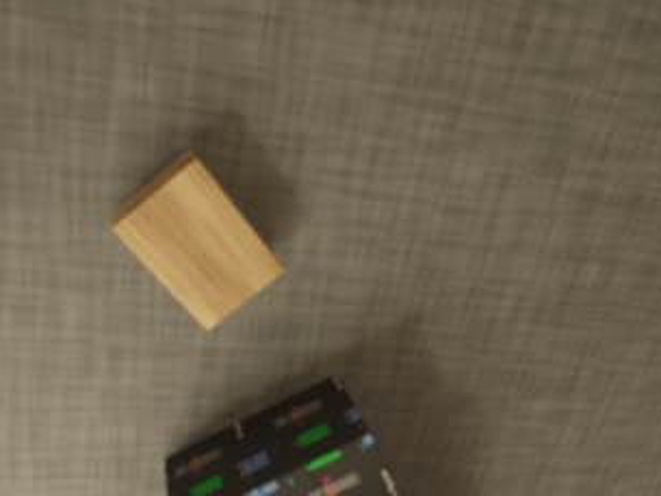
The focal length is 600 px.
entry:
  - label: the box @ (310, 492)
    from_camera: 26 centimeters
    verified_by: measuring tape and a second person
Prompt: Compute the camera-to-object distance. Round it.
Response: That's given as 26 centimeters.

